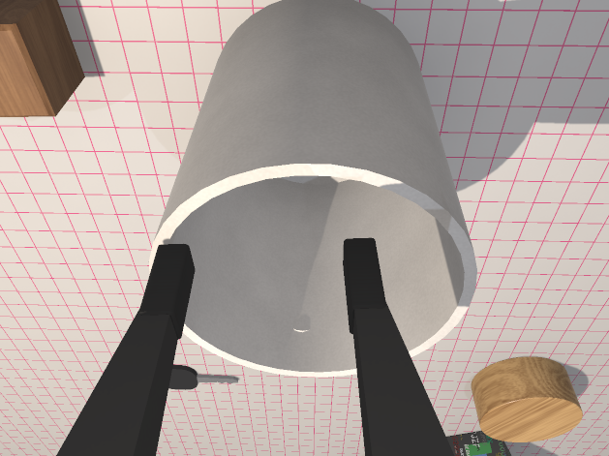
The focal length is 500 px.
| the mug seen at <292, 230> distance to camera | 7.8 inches |
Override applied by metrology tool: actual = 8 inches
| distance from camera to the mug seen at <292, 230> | 8 inches |
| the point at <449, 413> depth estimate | 15 inches |
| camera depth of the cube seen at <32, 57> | 6.4 inches |
